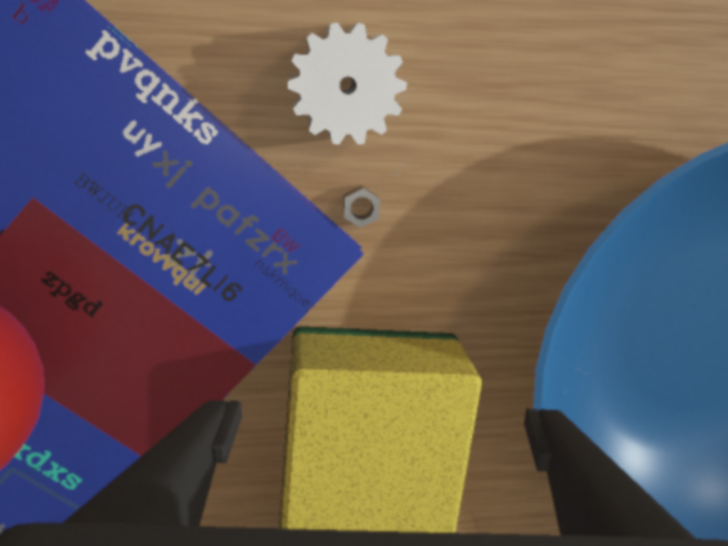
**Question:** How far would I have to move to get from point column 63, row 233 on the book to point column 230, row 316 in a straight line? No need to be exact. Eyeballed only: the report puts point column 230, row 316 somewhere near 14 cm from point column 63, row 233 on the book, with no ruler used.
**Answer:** I'd say 6 cm.

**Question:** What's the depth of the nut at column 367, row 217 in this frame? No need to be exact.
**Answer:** Somewhere near 24 cm.

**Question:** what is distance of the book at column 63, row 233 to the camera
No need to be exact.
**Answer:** Approximately 22 cm.

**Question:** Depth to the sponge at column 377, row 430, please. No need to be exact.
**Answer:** About 23 cm.

